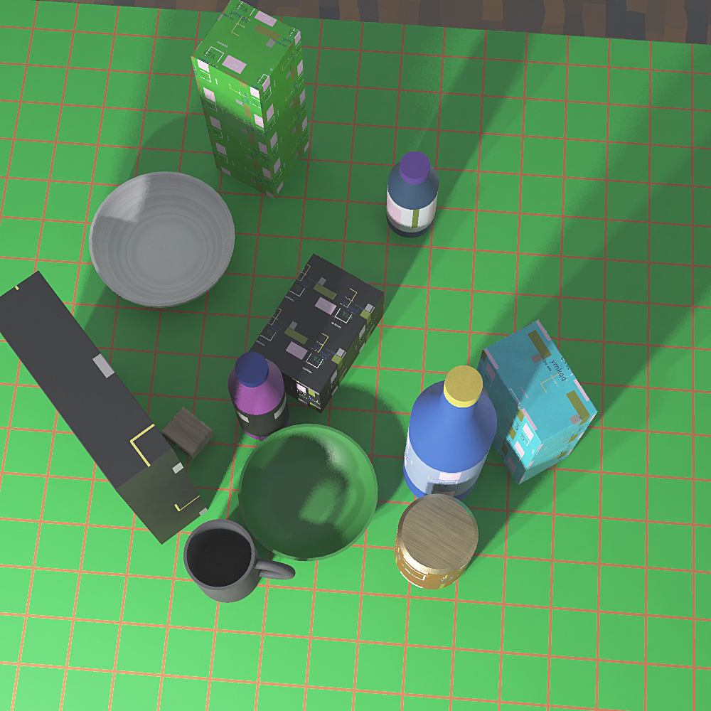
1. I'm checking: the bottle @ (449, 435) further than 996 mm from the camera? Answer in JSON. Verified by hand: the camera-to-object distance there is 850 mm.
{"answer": false}
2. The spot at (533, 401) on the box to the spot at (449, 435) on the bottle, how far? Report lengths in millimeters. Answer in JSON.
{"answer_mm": 78}
